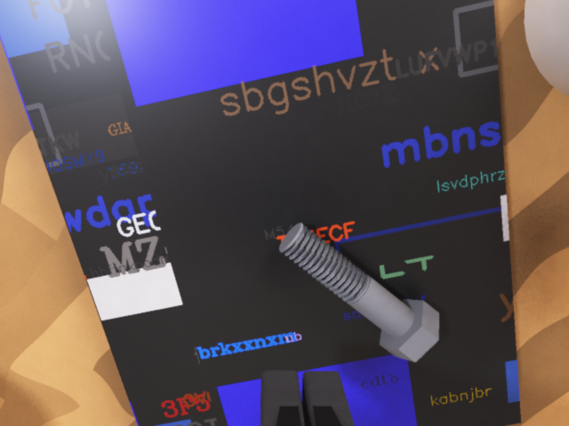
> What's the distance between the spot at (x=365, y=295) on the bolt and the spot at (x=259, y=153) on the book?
5.7 cm.
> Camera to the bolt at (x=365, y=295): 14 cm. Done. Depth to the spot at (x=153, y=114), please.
13.6 cm.
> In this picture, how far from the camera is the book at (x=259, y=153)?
14.1 cm.
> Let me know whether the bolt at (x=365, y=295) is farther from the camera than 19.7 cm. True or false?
False.
